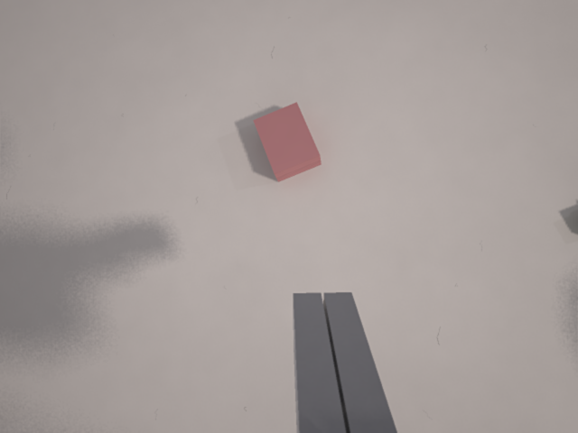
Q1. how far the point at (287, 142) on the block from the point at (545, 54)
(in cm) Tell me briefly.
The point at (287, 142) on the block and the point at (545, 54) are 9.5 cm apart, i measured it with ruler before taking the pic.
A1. 9.5 cm

